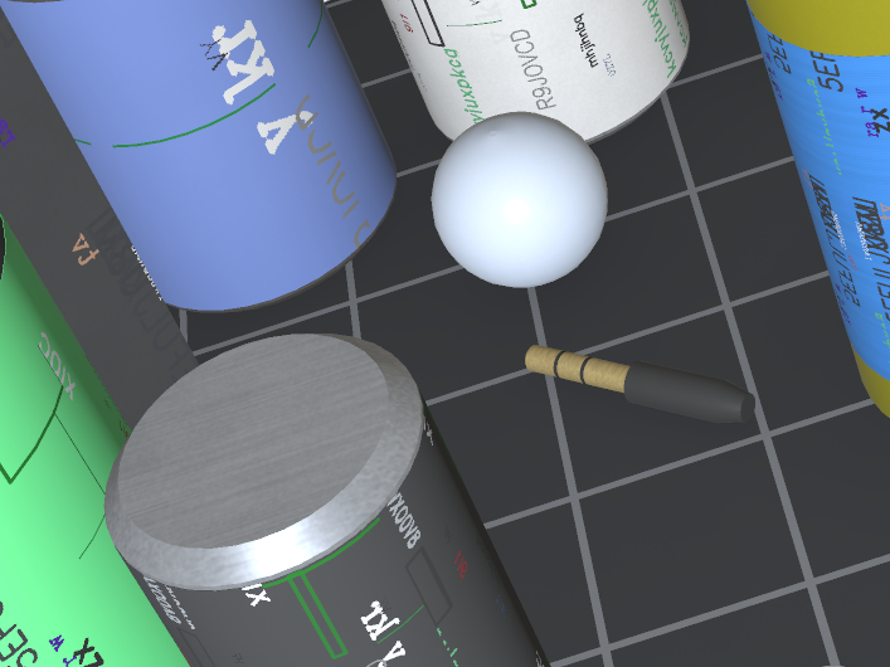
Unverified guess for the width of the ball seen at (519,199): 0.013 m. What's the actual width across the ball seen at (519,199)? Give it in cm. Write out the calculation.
Distance from the camera ≈ 58.0 cm
Opposite edges: (432, 200), (607, 200)
Span in pixels = 607 - 432 = 175 px
Focal length ≈ 2430 px
True span = distance from the camera · span in pixels / focal length = 58.0 · 175 / 2430 = 4.2 cm
